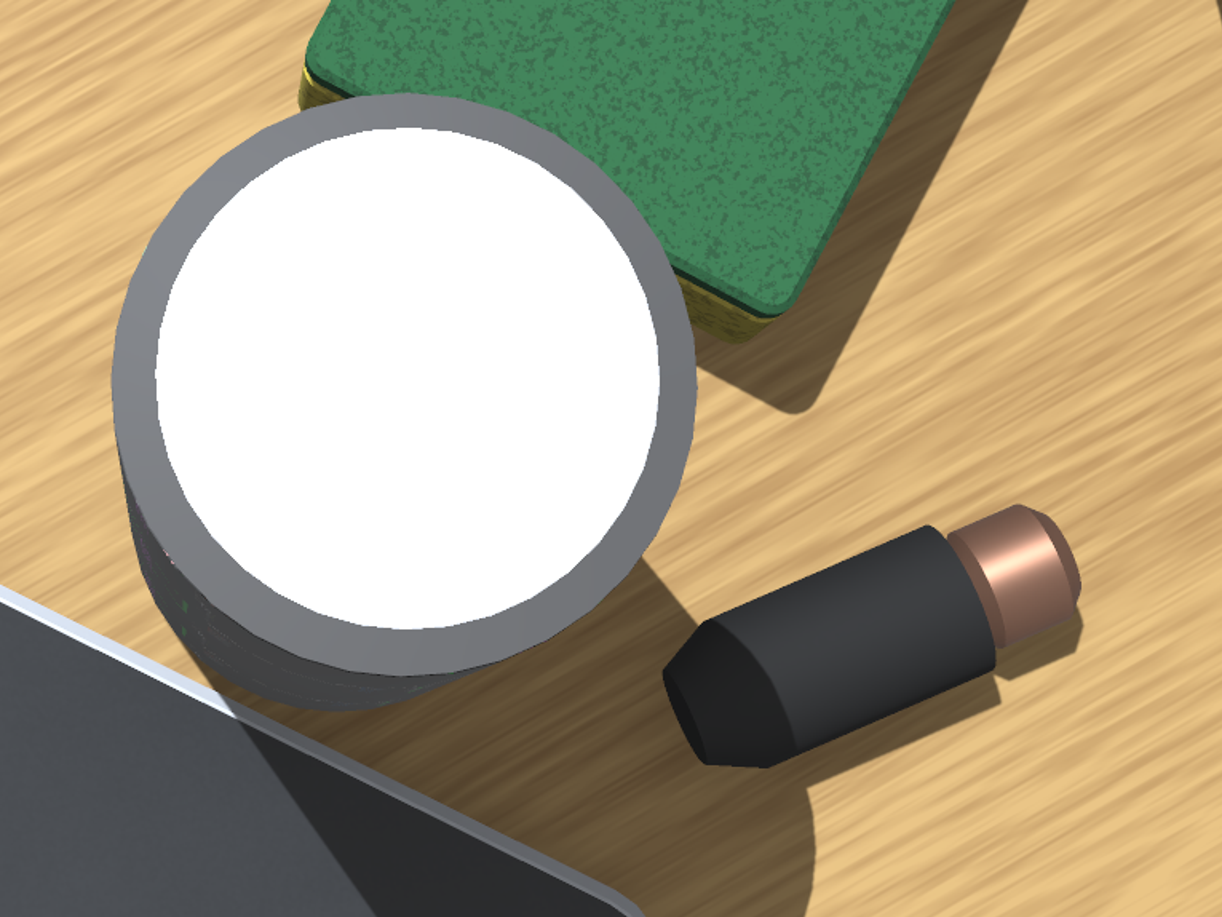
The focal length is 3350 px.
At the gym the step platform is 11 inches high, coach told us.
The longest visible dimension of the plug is 2.1 inches.
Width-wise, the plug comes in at 0.8 inches.
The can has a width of 2.1 inches.
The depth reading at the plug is 16.2 inches.
